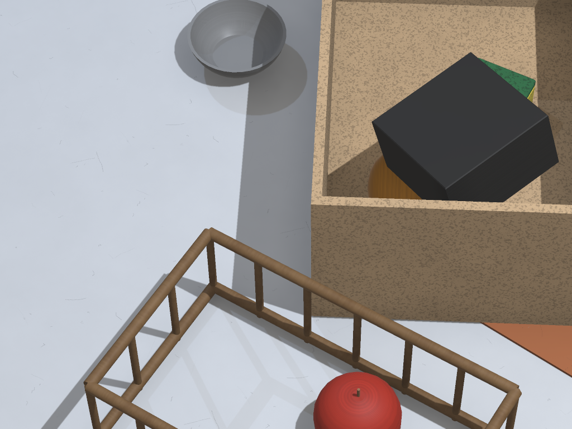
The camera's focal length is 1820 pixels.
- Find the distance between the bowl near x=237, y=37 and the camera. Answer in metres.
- About 1.8 m
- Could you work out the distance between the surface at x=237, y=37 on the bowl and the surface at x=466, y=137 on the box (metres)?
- About 0.35 m
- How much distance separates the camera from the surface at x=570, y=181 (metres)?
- About 1.69 m
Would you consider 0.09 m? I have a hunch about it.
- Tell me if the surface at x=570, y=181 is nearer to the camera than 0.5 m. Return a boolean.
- False
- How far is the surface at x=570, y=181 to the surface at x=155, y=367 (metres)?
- About 0.43 m
